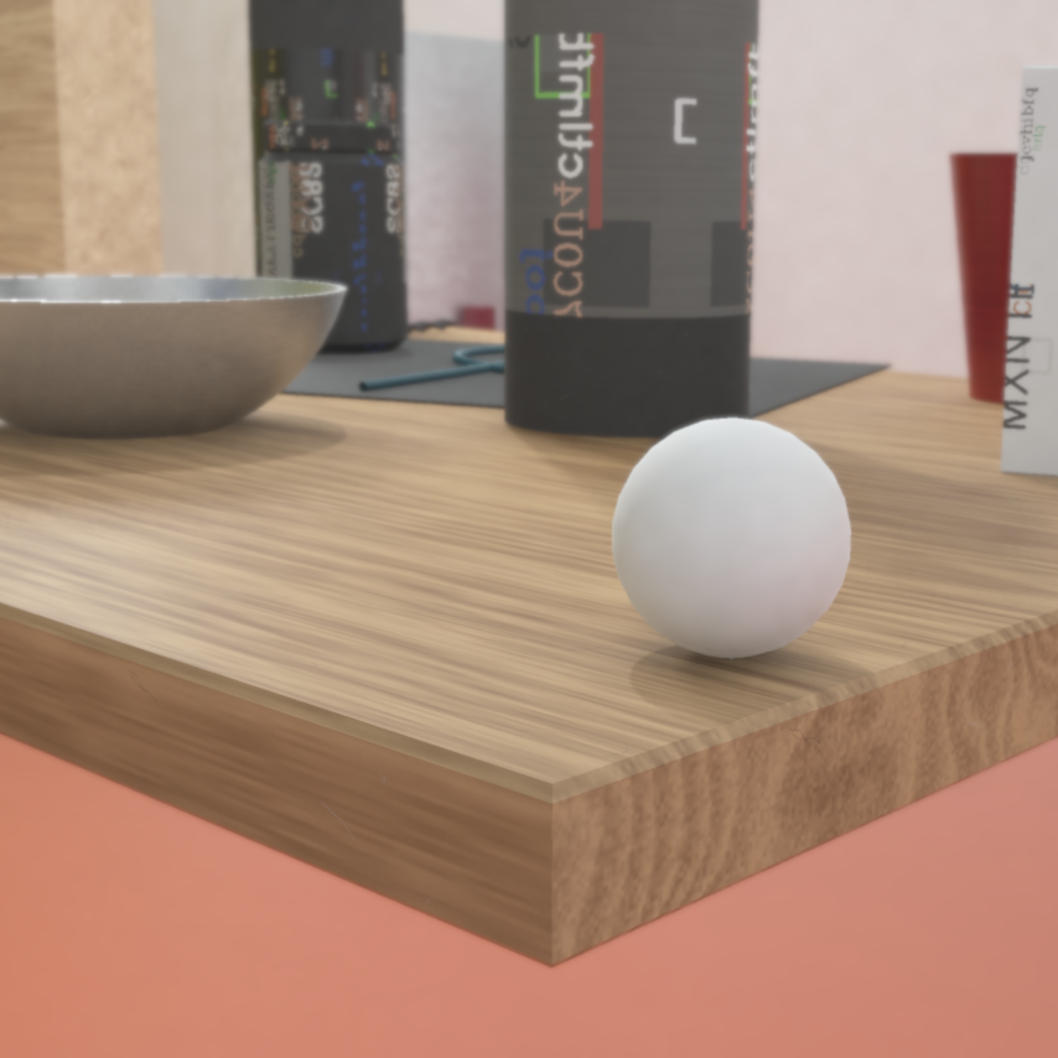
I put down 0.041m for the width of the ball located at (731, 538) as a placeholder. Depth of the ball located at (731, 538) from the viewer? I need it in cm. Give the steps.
Real span ≈ 4.2 cm
Endpoints: (612, 537), (850, 537)
Span in the image = 850 - 612 = 238 px
Focal length ≈ 1740 px
Distance from the camera = focal length * real span / span in the image = 1740 * 4.2 / 238 = 30.7 cm
